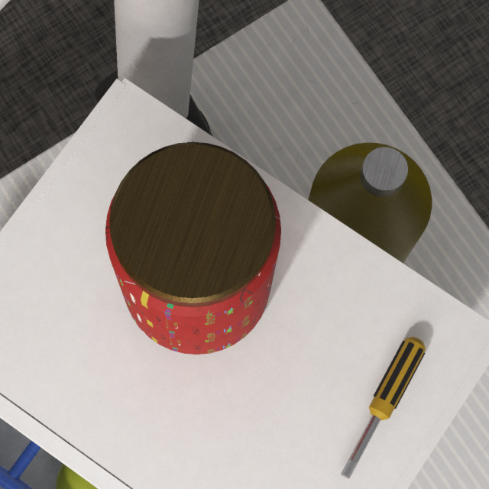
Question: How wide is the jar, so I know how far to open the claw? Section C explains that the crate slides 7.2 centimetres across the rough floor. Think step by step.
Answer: Depth ≈ 62.6 cm
Edges: (105, 228), (275, 265)
Apparent size = sqrt((275 - 105)^2 + (265 - 228)^2) = 174 px
Focal length ≈ 1260 px
Real size = depth * apparent size / focal length = 62.6 * 174 / 1260 = 8.6 cm
